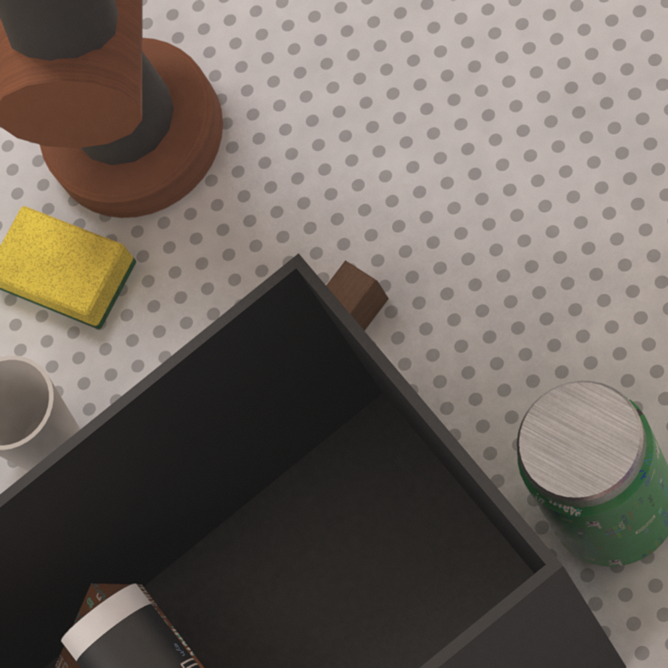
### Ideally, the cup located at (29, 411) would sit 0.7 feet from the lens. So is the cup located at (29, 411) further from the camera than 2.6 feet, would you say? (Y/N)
Y

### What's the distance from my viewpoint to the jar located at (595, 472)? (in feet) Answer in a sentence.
The depth is 5.6 feet.

